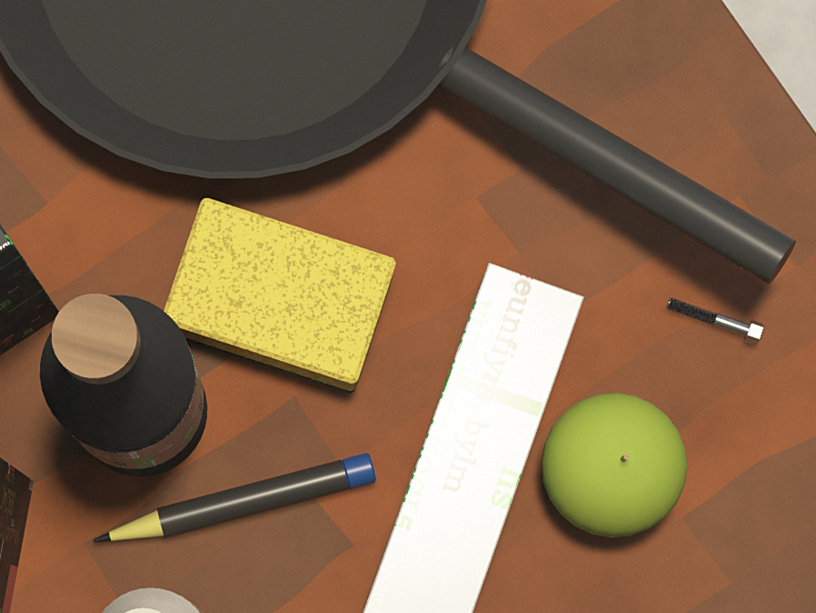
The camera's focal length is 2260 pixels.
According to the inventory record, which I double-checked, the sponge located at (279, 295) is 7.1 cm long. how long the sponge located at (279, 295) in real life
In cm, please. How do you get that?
Real size = 7.1 cm (as stated)
There's nothing to calculate: the length is 7.1 cm.
